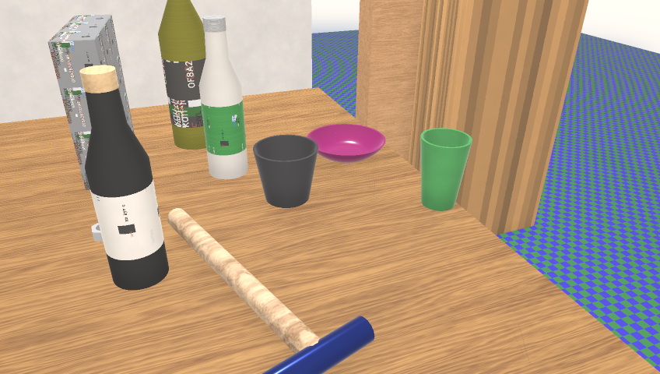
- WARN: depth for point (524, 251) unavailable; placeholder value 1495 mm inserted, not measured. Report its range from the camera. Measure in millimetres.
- roughly 1960 mm
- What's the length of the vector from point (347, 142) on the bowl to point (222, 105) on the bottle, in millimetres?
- roughly 250 mm
